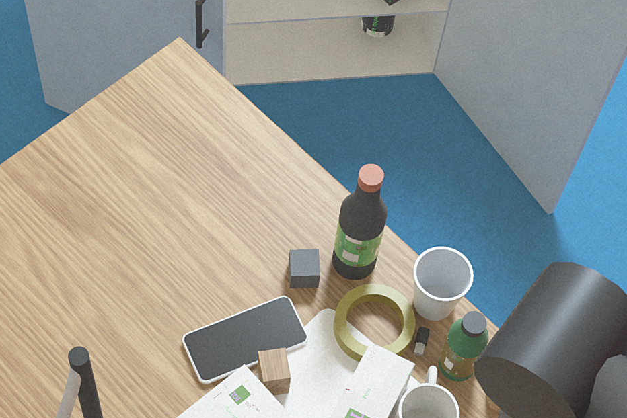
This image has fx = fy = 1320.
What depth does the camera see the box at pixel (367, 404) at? approximately 160.2 cm
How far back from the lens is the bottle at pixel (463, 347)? approximately 162 cm
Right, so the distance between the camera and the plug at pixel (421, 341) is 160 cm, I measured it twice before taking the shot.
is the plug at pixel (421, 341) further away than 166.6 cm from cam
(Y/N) N
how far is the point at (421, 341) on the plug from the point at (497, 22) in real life approximately 90.4 cm
